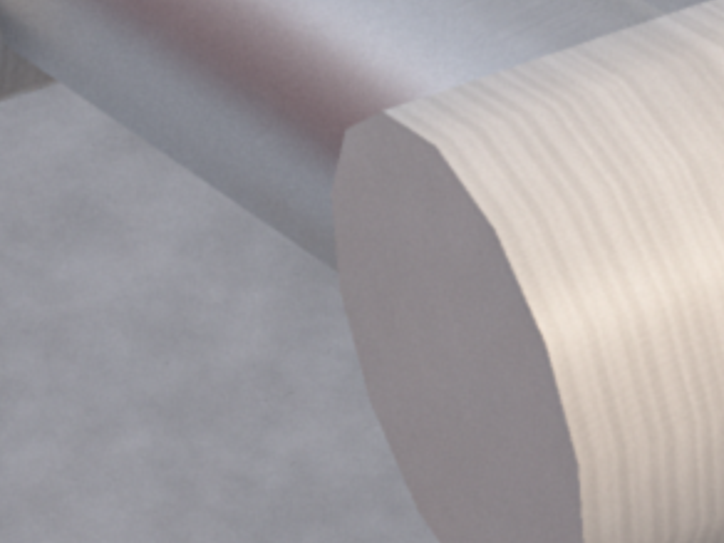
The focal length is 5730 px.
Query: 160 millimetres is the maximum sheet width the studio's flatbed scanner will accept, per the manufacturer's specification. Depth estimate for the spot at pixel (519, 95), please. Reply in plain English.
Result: The spot at pixel (519, 95) is at a depth of 1102 millimetres.
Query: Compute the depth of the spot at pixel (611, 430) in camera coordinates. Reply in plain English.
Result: The depth of the spot at pixel (611, 430) is 1073 millimetres.
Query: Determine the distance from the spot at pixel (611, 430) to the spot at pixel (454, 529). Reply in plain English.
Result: Taking depth into account, the spot at pixel (611, 430) and the spot at pixel (454, 529) are 81 millimetres apart.
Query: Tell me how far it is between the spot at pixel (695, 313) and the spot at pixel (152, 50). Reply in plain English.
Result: Taking depth into account, the spot at pixel (695, 313) and the spot at pixel (152, 50) are 197 millimetres apart.
